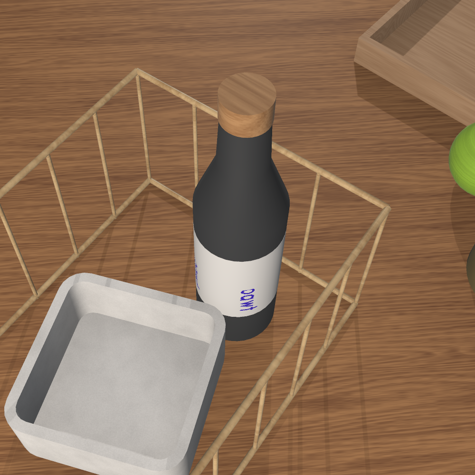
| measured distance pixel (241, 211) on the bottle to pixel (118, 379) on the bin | 0.181 m. |
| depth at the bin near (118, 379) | 0.529 m. |
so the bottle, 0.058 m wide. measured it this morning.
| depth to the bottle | 0.42 m. |
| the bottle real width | 0.058 m. |
